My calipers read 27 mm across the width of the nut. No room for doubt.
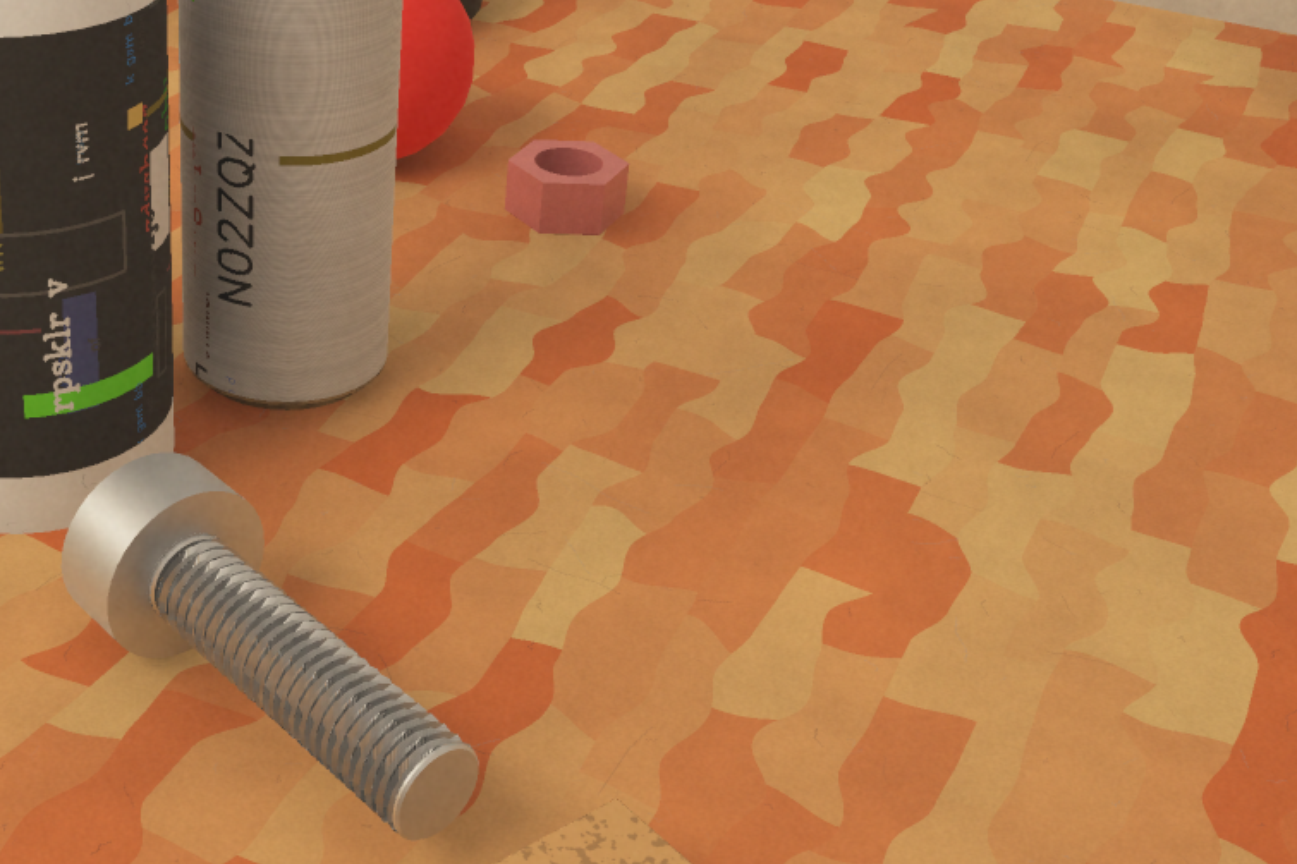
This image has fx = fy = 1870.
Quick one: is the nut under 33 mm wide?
yes

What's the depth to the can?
about 324 mm

